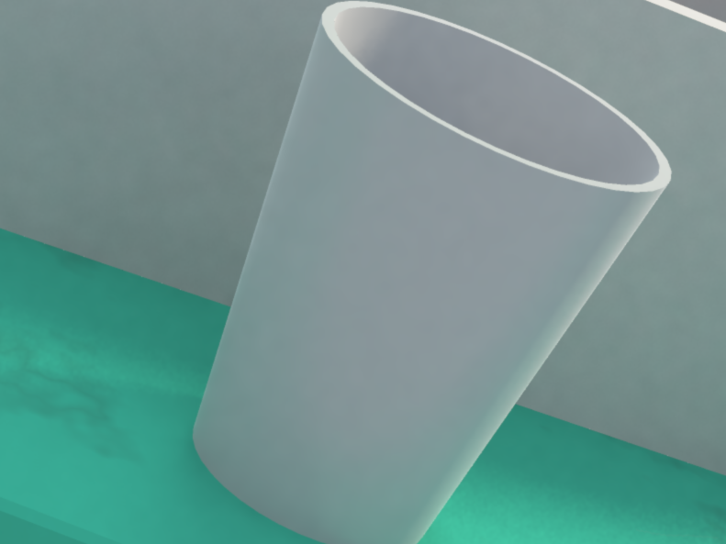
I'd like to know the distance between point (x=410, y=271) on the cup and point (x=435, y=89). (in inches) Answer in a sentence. The direct distance between point (x=410, y=271) on the cup and point (x=435, y=89) works out to 3.1 in.
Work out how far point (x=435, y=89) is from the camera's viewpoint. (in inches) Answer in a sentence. The z-distance from the camera to point (x=435, y=89) is 24.7 in.
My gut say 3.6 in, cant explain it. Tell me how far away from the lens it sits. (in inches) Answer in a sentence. In camera coordinates, point (x=435, y=89) has a depth of 24.7 in.
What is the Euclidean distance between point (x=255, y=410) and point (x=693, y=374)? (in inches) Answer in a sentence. In the real scene, point (x=255, y=410) and point (x=693, y=374) are separated by 7.1 in, point to point.
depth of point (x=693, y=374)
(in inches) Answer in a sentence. The distance from the camera to point (x=693, y=374) is 28.6 in.
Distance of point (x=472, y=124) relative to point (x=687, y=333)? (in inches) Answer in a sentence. Taking depth into account, point (x=687, y=333) and point (x=472, y=124) are 4.8 in apart.
